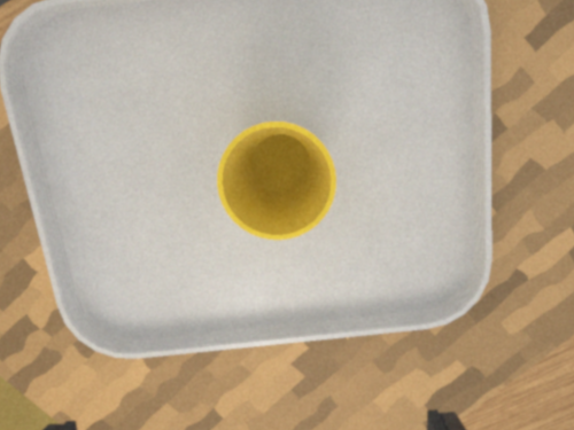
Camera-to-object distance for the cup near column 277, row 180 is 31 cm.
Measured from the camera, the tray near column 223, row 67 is 30 cm away.
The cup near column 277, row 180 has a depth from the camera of 31 cm.
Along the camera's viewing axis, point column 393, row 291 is 32.8 cm out.
